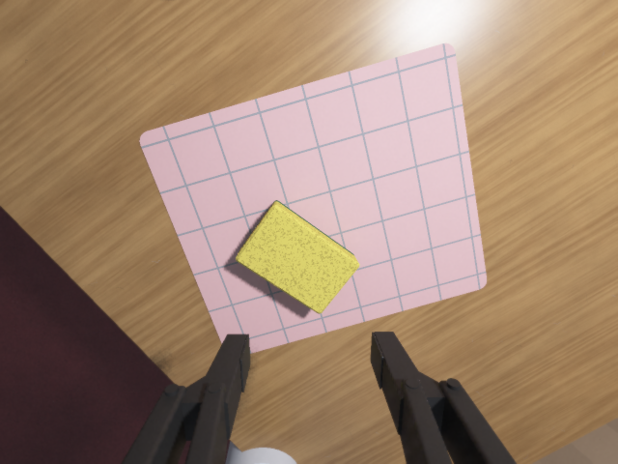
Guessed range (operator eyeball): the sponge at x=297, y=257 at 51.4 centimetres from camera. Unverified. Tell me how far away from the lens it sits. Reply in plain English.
That's 26.7 centimetres.

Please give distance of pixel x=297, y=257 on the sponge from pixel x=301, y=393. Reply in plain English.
approx 16.7 centimetres

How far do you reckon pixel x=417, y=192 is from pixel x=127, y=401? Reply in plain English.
It's about 158.2 centimetres.

